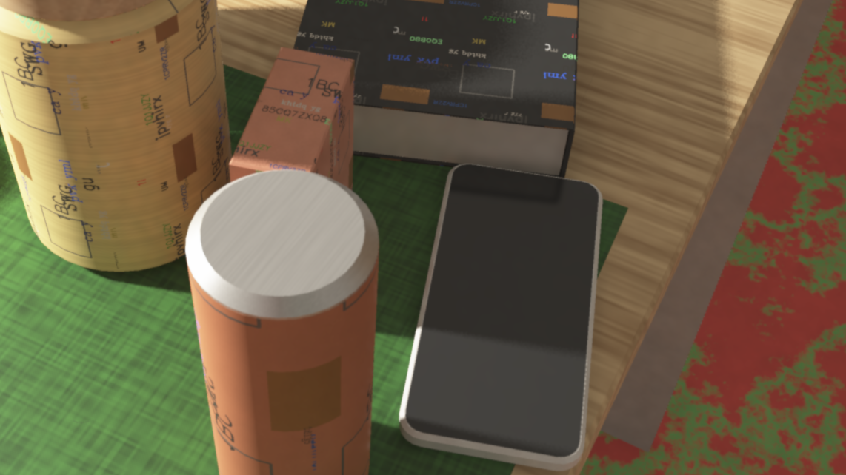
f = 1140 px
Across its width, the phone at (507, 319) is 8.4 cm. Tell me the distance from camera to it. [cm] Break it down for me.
Actual size ≈ 8.4 cm (as stated)
Opposite edges: (422, 299), (593, 330)
Apparent size = √((593 − 422)² + (330 − 299)²) = 174 px
Depth = focal length × actual size ÷ apparent size = 1140 × 8.4 ÷ 174 = 55.0 cm
